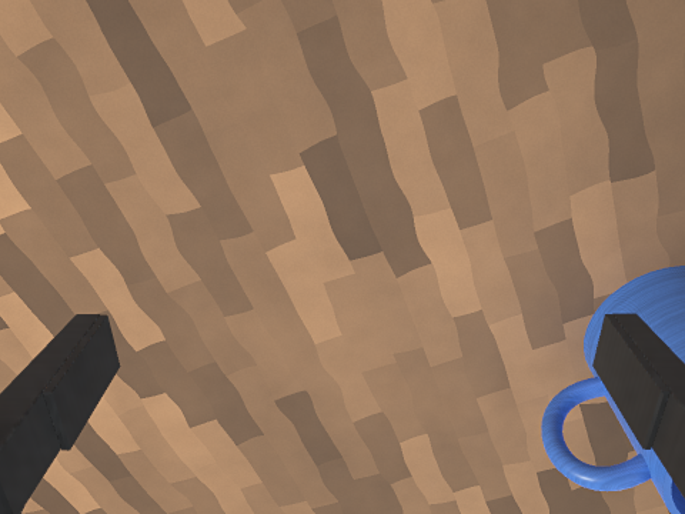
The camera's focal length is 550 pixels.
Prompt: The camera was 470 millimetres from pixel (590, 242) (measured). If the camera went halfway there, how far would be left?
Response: 235 millimetres

